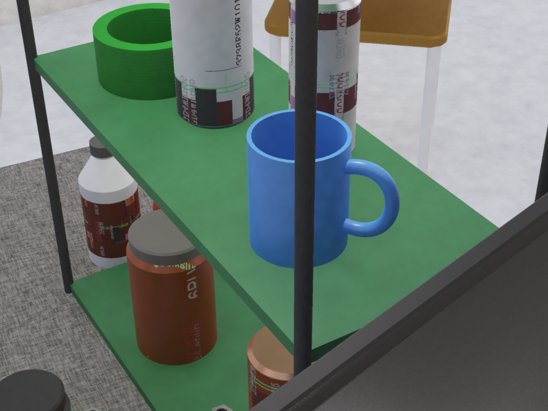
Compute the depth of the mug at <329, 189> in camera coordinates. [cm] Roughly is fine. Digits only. 64
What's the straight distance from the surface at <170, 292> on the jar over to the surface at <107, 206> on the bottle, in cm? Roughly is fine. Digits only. 20
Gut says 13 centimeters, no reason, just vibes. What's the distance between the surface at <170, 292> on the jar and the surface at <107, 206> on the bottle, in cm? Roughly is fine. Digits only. 20
